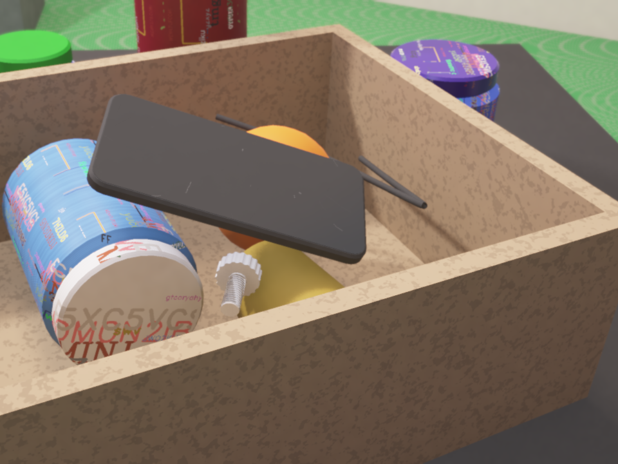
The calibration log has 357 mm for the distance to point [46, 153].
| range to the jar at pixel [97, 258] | 298 mm |
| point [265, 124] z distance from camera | 448 mm |
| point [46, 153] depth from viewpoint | 357 mm |
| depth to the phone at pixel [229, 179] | 312 mm |
